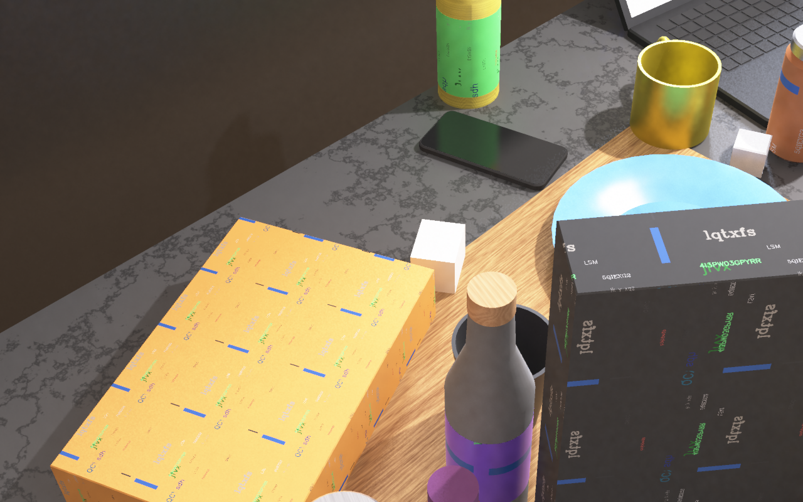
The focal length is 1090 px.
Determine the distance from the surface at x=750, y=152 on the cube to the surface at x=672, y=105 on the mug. 0.086 m
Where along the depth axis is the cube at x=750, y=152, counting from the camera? 1.047 m
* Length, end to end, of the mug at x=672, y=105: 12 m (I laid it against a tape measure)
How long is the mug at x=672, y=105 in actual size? I think there's been a mix-up: it looks like 0.111 m, not 12 m.
